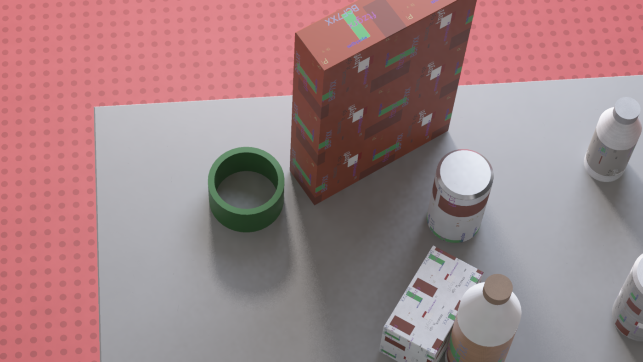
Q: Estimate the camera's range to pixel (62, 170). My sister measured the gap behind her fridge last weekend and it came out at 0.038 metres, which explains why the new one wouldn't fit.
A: approximately 2.61 metres
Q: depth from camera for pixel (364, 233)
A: approximately 1.86 metres
